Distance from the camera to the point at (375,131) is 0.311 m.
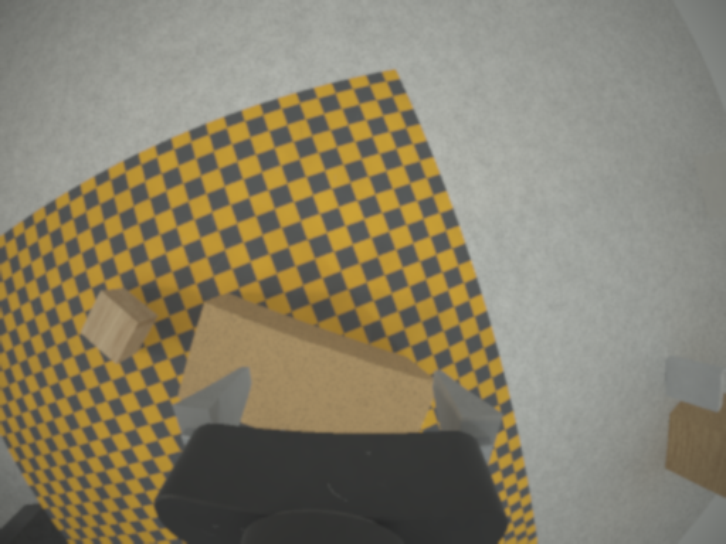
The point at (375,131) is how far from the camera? 0.311 m
